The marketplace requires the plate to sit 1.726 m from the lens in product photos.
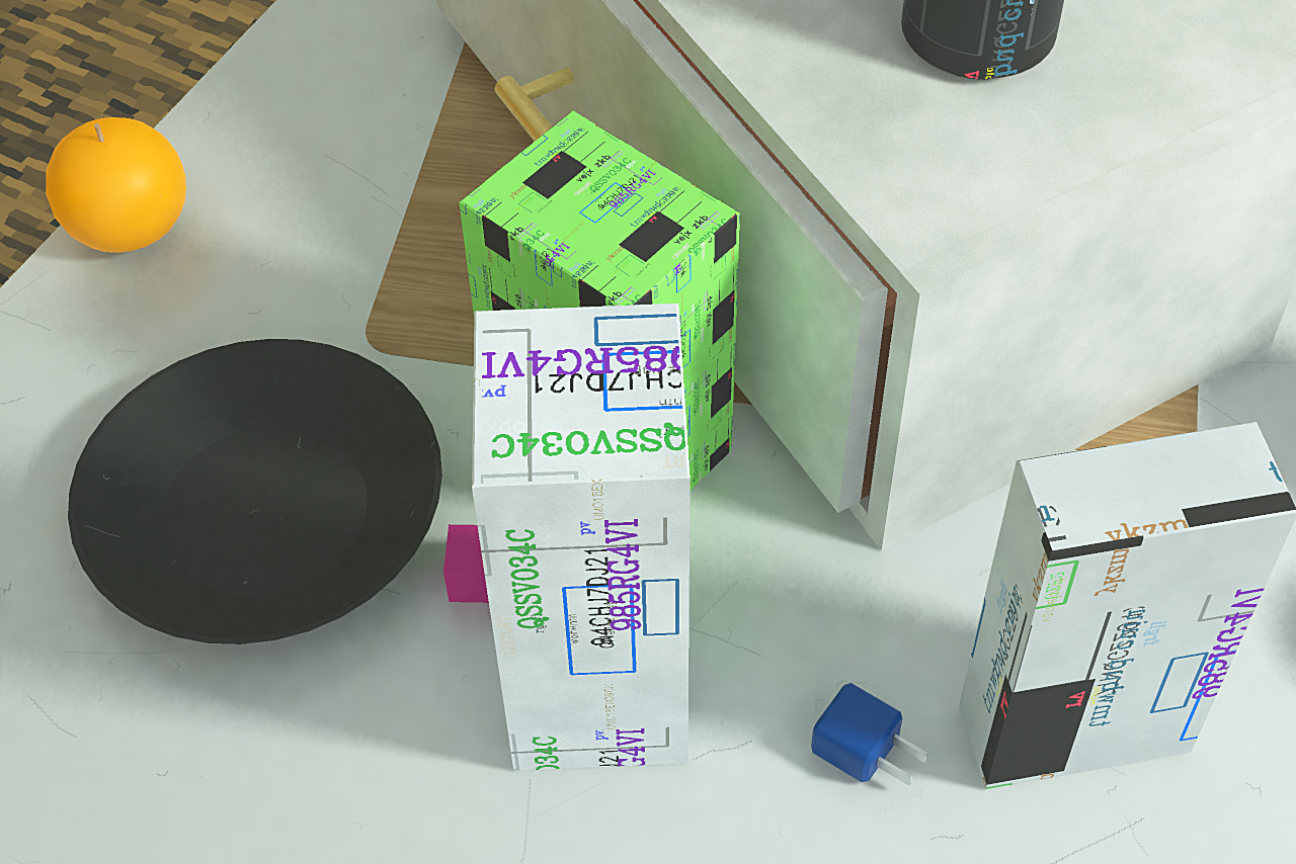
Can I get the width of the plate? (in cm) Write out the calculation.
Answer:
Distance from the camera ≈ 88.6 cm
Edges: (80, 561), (430, 421)
Size in pixels = √((430 − 80)² + (561 − 421)²) = 377 px
Focal length ≈ 1980 px
Real size = distance from the camera × size in pixels / focal length = 88.6 × 377 / 1980 = 16.9 cm
